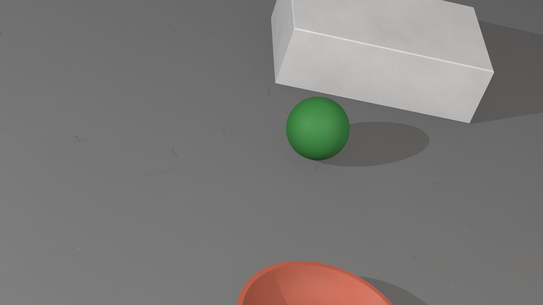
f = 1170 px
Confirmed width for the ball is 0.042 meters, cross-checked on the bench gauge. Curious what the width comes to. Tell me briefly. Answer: Width-wise, the ball comes in at 0.042 meters.
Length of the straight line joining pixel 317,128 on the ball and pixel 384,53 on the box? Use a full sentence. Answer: The straight-line distance between pixel 317,128 on the ball and pixel 384,53 on the box is 0.104 meters.
